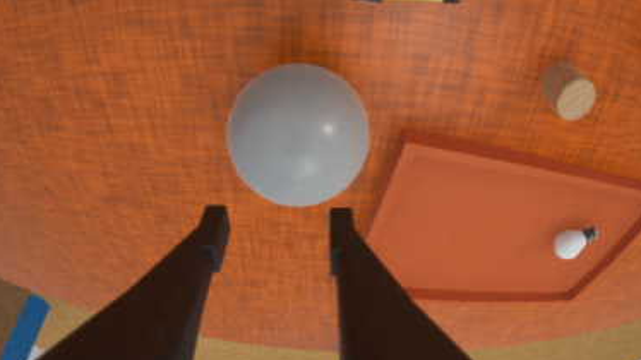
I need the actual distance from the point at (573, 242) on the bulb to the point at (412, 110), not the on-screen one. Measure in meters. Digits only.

0.181

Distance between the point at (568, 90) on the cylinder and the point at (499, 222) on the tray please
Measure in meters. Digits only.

0.125

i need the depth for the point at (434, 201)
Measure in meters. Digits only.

0.236

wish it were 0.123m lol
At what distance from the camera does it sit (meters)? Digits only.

0.236

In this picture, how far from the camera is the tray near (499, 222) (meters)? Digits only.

0.248

